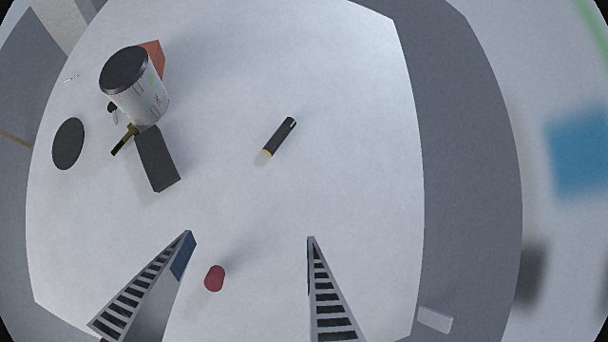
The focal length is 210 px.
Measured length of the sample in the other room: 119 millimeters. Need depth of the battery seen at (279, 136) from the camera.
The depth is 297 millimeters.
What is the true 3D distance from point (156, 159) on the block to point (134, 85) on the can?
I get 106 millimeters.
